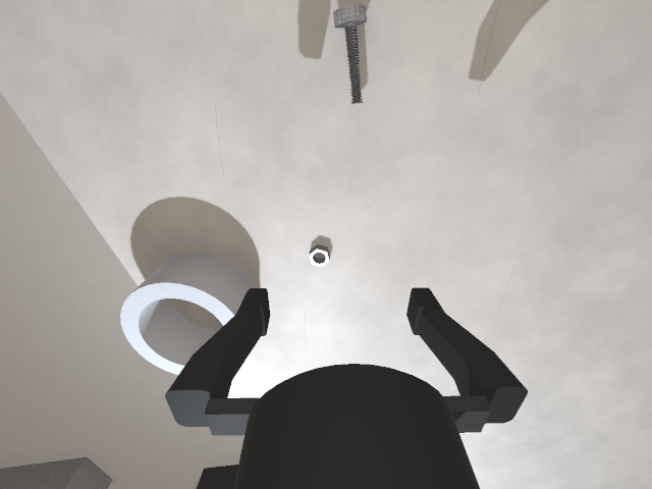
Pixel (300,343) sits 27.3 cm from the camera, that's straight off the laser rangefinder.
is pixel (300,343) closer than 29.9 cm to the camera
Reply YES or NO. YES
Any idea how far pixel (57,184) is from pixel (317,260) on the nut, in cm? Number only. 92.8
